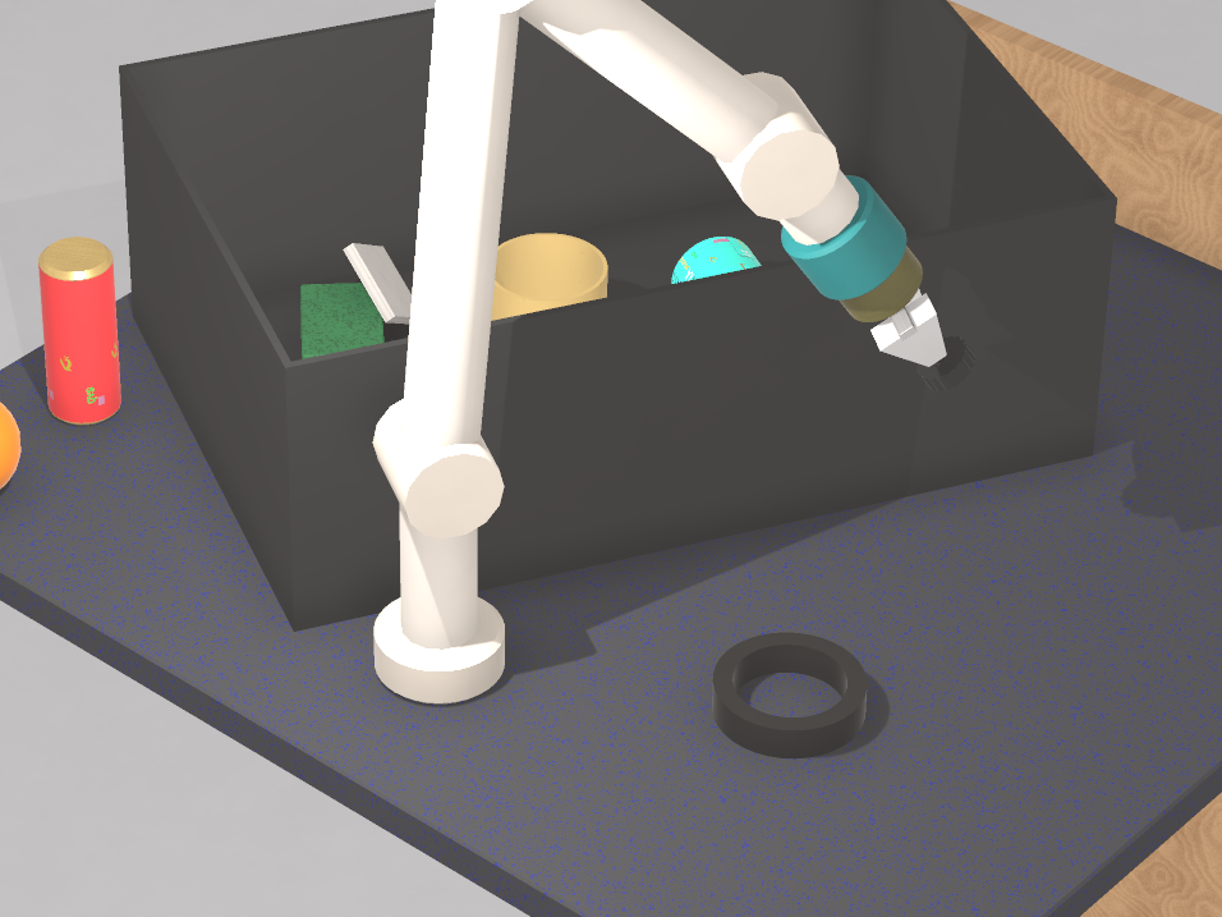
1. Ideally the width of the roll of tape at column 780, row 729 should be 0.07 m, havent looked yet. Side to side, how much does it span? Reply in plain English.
The span of the roll of tape at column 780, row 729 from edge to edge is 0.1 m.
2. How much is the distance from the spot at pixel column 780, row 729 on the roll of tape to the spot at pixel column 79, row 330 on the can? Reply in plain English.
The segment joining the spot at pixel column 780, row 729 on the roll of tape and the spot at pixel column 79, row 330 on the can has a length of 0.61 m.
